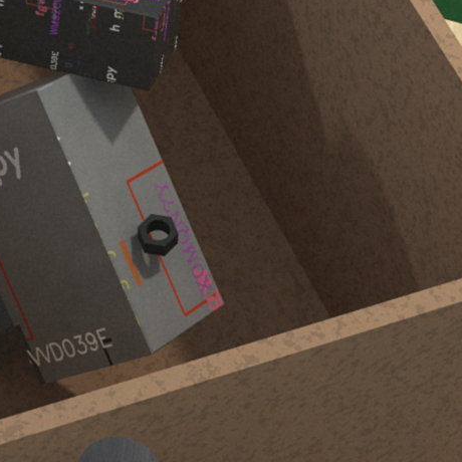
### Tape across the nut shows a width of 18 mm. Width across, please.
18 mm.

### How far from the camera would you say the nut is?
Approx. 1142 mm.

